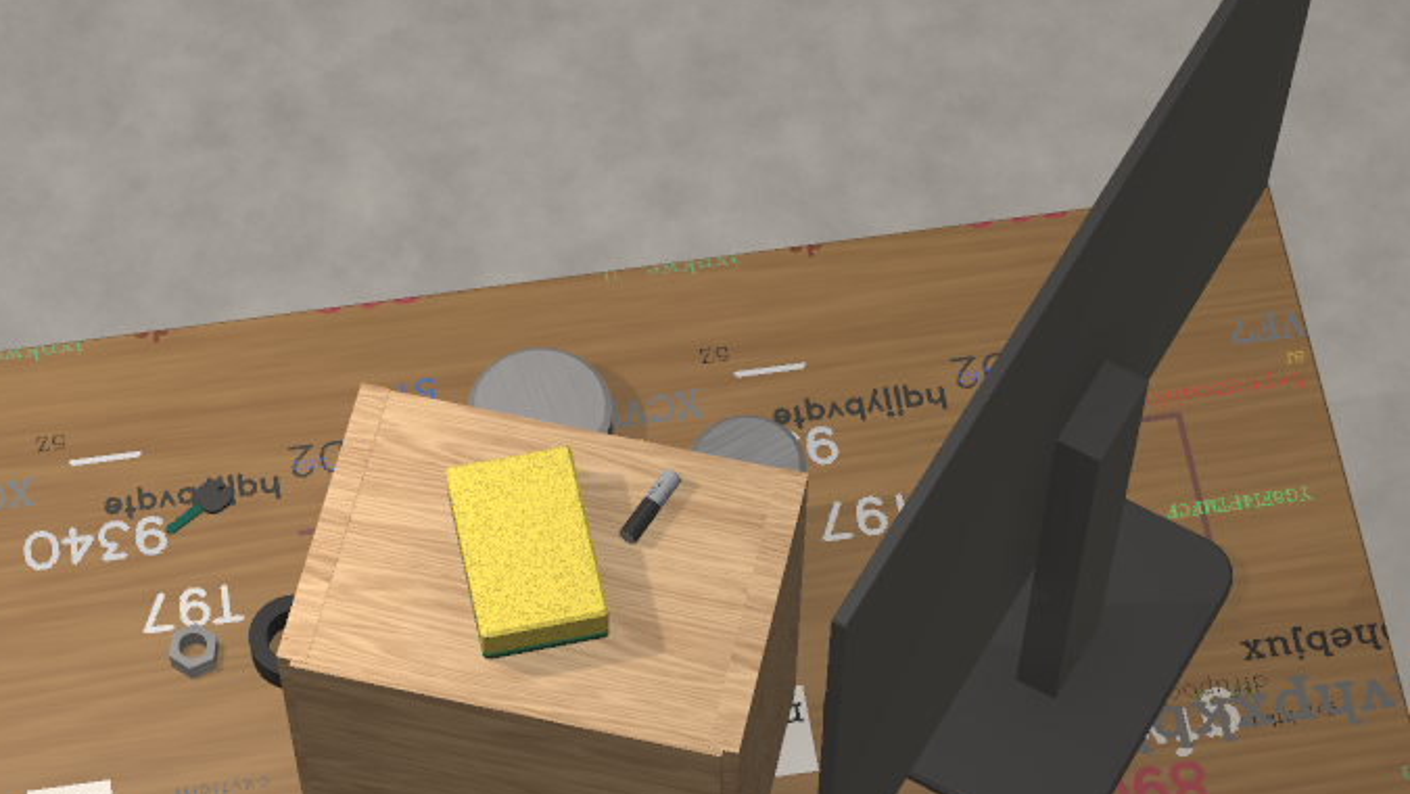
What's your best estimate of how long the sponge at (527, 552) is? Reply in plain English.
About 0.1 m, I think.
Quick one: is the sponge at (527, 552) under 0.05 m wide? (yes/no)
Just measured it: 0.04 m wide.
yes
